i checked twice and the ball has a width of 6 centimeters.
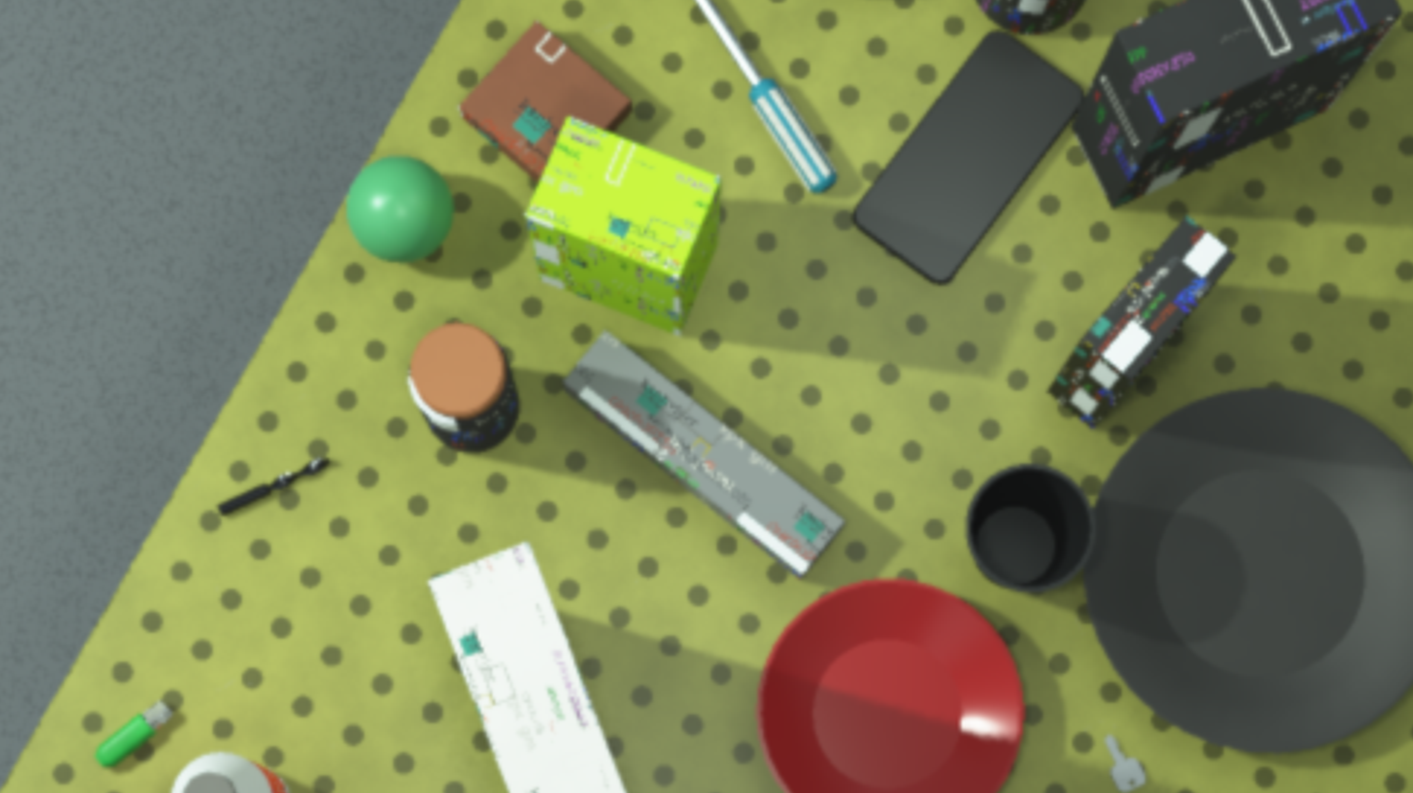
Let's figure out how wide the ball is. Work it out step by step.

Actual span ≈ 6.0 cm, as given
Answer: 6.0 cm
